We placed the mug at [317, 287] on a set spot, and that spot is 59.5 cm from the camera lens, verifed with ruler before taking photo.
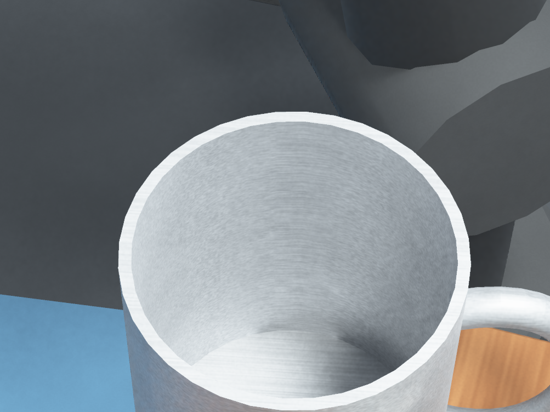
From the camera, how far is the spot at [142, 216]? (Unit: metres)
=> 0.509
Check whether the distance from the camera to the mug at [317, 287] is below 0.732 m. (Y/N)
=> Y.
